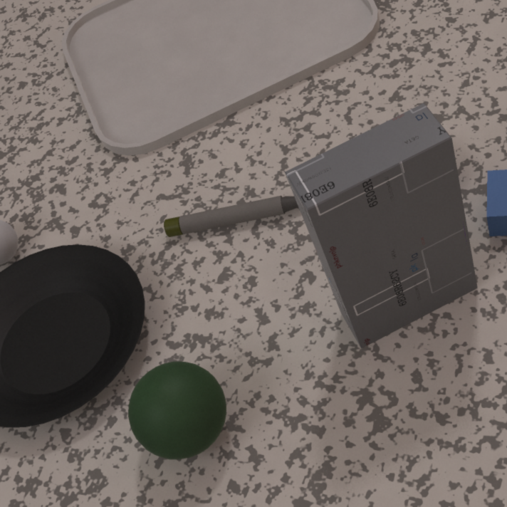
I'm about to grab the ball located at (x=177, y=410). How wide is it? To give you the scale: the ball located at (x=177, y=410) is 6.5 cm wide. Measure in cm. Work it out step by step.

Real size ≈ 6.5 cm (as stated)
So the width is 6.5 cm.
